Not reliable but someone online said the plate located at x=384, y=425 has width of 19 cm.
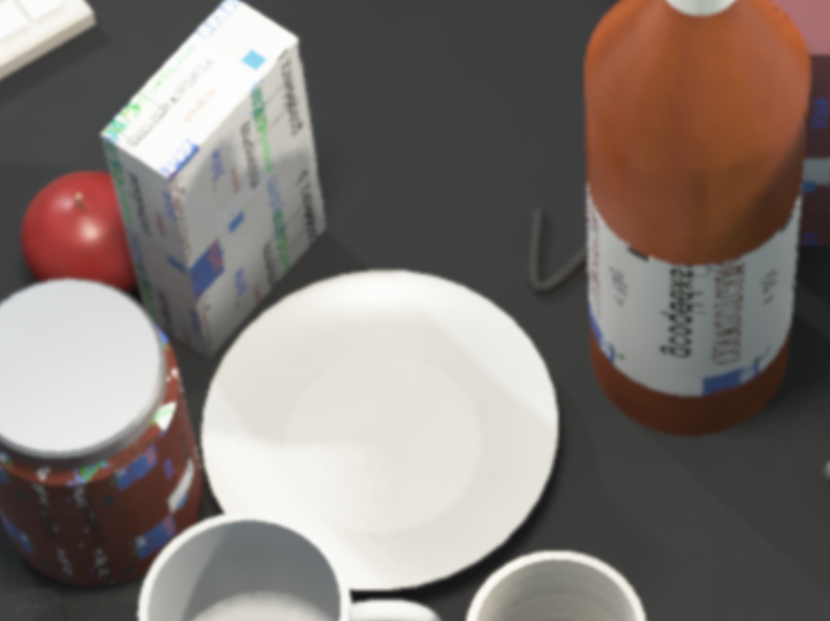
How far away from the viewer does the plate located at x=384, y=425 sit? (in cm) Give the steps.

Real size ≈ 15.2 cm
Edge pixels: (239, 337), (529, 509)
Size in pixels = sqrt((529 - 239)^2 + (509 - 337)^2) = 337 px
Focal length ≈ 3600 px
Depth = focal length * real size / size in pixels = 3600 * 15.2 / 337 = 162.4 cm
